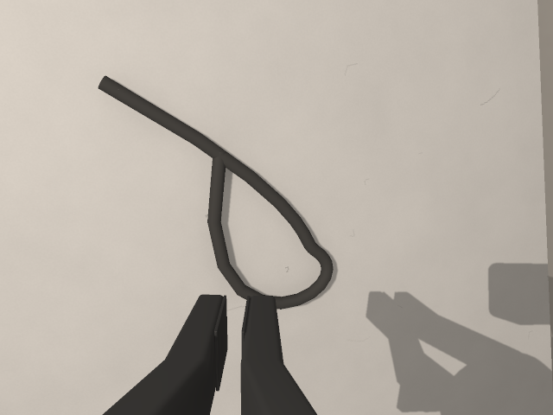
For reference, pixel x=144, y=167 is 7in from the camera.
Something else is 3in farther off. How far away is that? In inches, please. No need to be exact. 10in
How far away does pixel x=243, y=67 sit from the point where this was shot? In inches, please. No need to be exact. Roughly 7in
